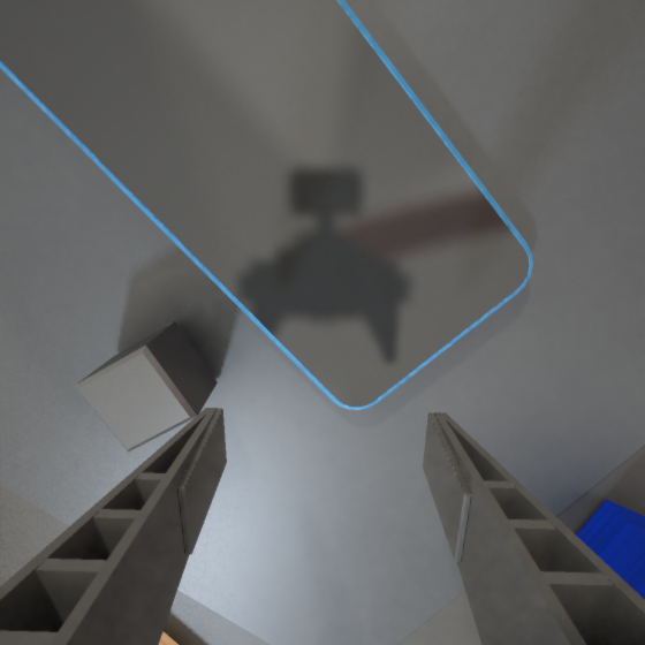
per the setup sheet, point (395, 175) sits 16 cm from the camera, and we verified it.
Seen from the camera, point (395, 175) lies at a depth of 16 cm.
